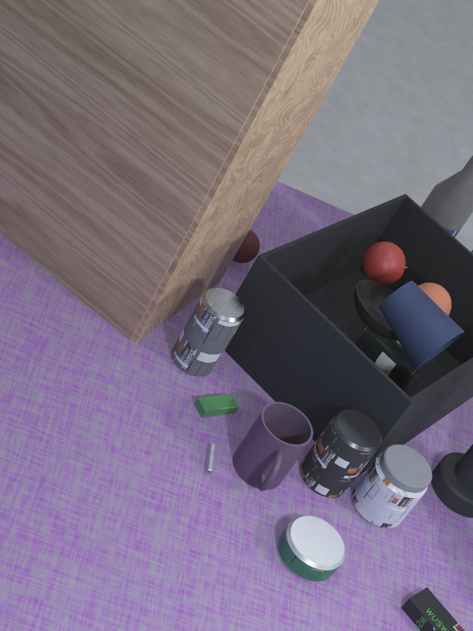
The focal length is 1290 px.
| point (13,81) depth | 1.75 metres |
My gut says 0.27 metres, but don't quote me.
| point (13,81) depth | 1.75 metres |
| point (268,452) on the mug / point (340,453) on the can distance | 0.1 metres |
